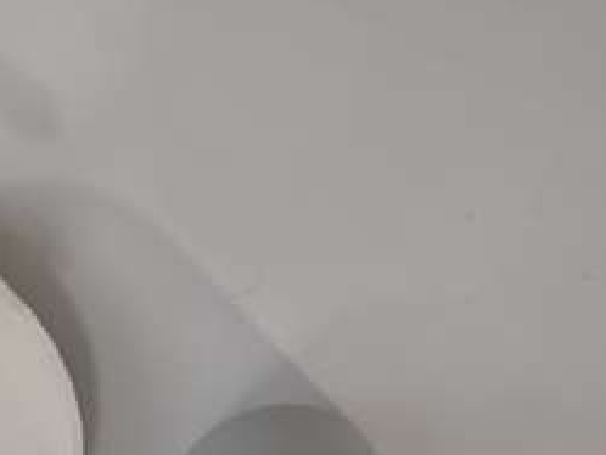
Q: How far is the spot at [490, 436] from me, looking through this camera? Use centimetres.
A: 27.8 cm
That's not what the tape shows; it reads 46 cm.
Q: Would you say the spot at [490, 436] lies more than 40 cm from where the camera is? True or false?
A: true
